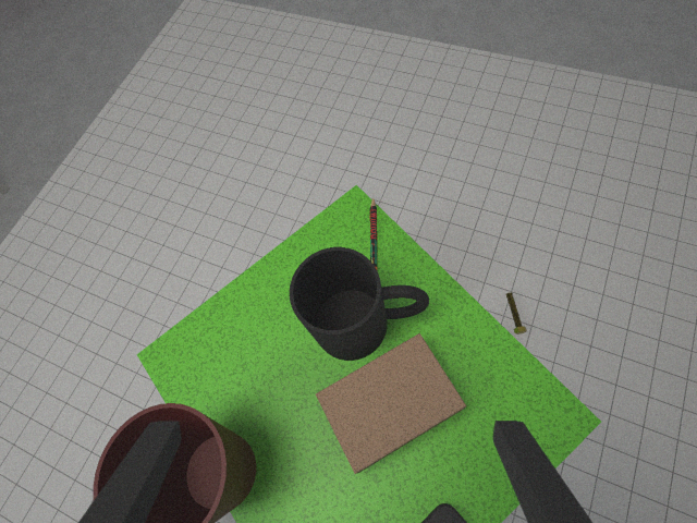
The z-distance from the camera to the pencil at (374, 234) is 17.6 inches.
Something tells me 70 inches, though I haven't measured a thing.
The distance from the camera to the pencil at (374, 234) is 17.6 inches.
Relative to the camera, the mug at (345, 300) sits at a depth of 16.8 inches.
